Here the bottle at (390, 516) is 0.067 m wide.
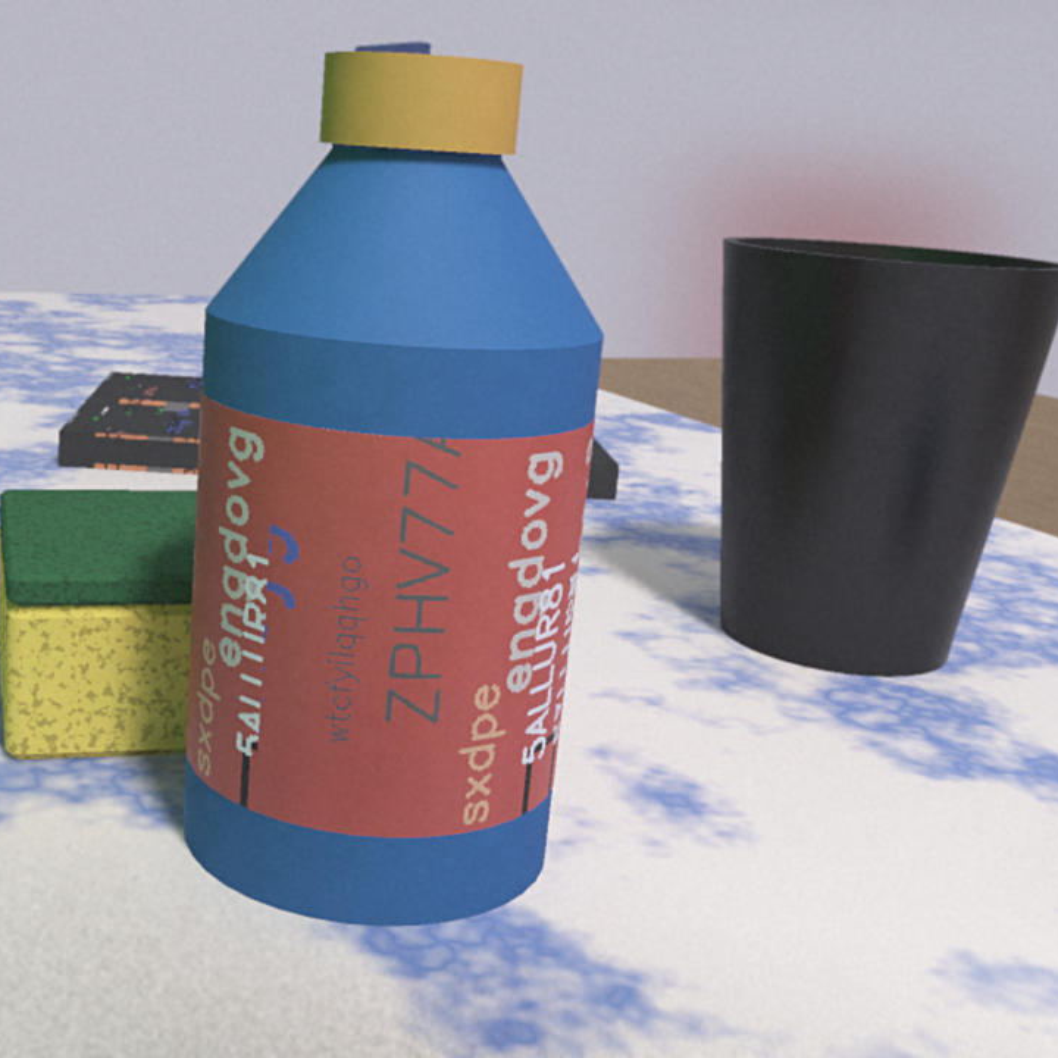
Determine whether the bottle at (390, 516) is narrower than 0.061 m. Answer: Nope
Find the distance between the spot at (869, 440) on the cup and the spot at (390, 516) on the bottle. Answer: 0.19 m
